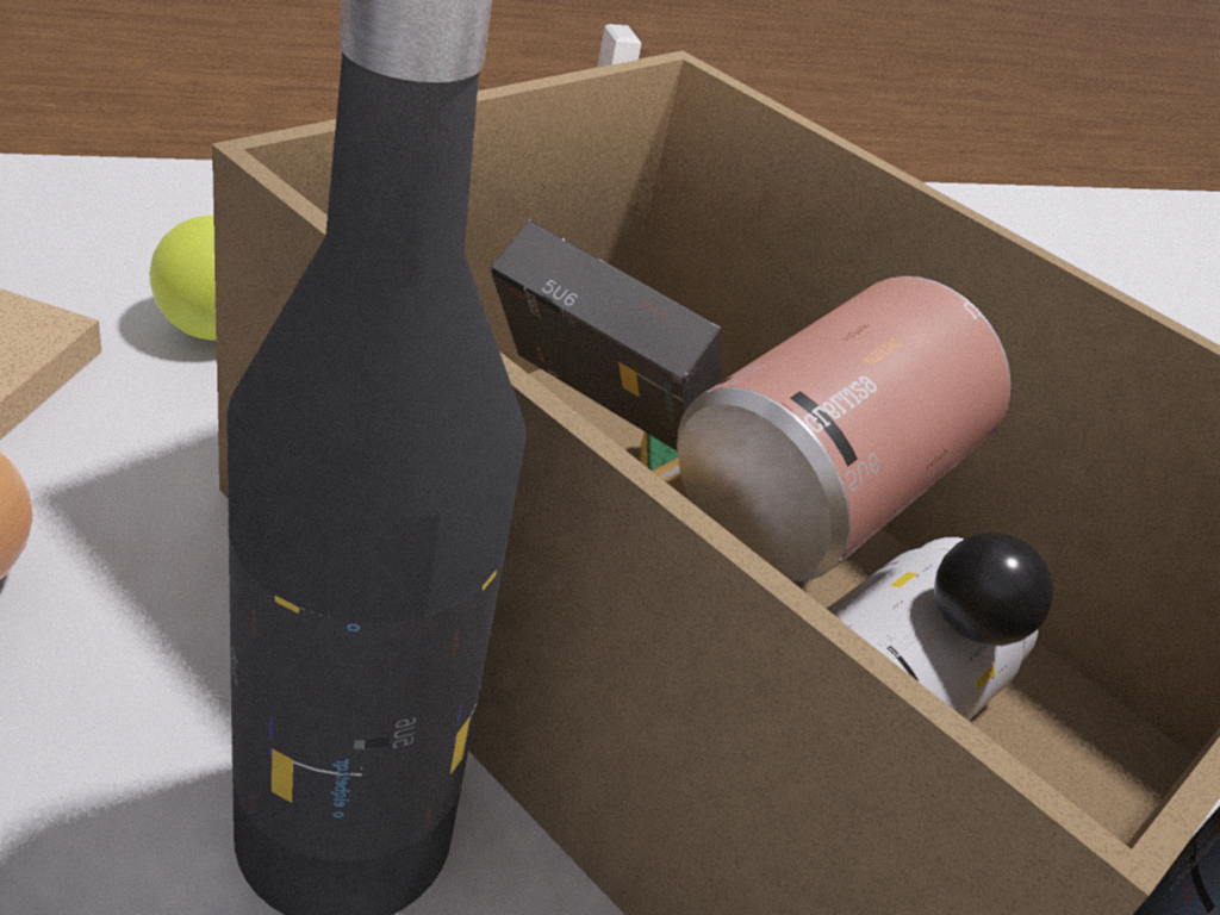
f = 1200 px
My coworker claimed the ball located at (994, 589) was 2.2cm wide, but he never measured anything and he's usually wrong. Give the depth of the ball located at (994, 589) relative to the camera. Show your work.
True size ≈ 4.1 cm
Edge pixels: (940, 562), (1046, 615)
Size in the image = sqrt((1046 - 940)^2 + (615 - 562)^2) = 119 px
Depth = focal length * true size / size in the image = 1200 * 4.1 / 119 = 41.3 cm
